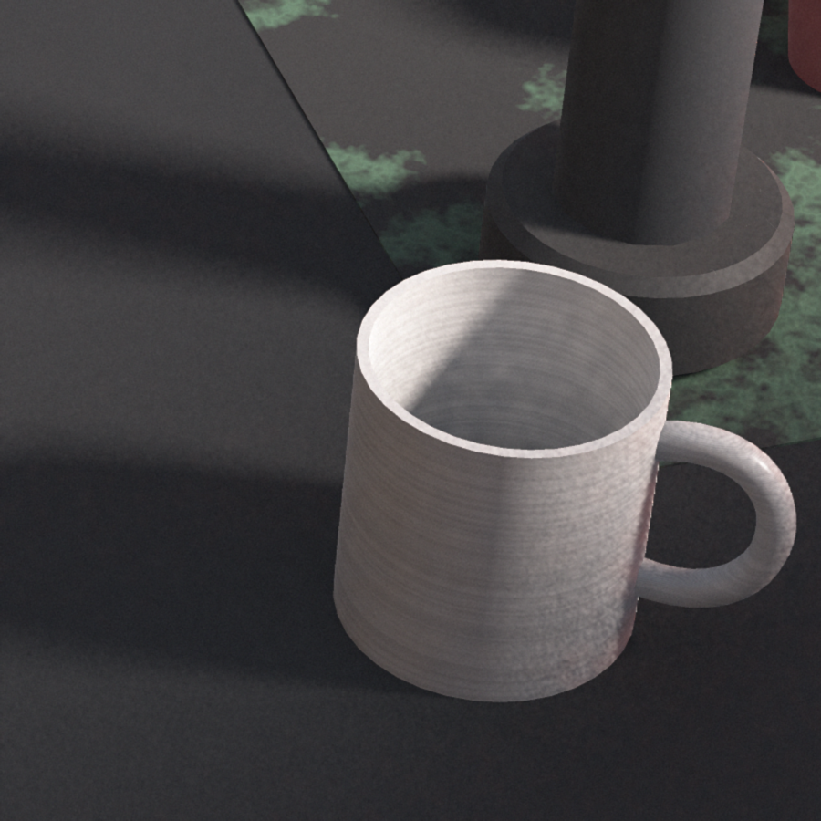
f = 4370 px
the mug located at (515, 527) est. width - 4.4 in
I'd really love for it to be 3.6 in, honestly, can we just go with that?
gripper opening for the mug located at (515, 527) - 4.4 in
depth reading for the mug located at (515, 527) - 41.6 in
